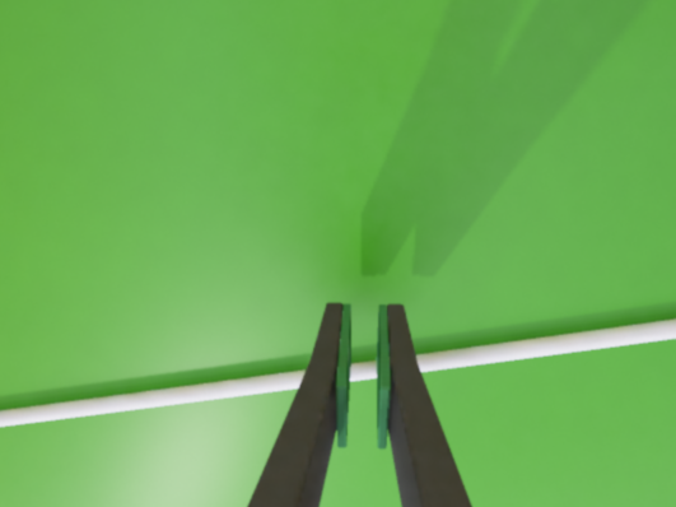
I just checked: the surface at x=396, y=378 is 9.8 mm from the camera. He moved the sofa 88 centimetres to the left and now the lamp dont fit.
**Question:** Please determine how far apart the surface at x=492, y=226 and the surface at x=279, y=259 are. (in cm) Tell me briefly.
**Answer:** ~6.3 centimetres

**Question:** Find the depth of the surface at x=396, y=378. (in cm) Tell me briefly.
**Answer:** About 9.8 centimetres, going by the photo. Is 9.8 mm a typo?

